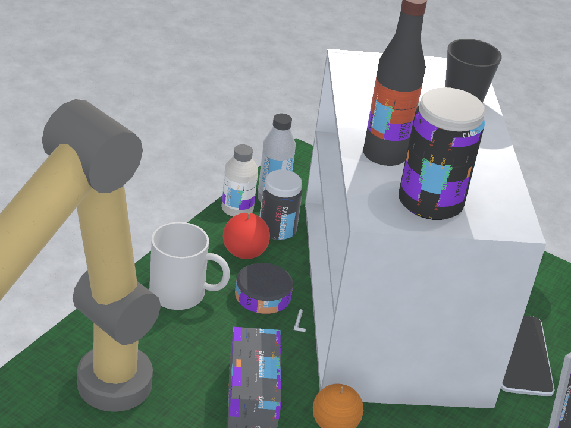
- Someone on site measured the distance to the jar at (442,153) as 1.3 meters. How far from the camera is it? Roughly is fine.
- It's 1.3 meters away.
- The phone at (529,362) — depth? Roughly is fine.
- That's 1.6 meters.
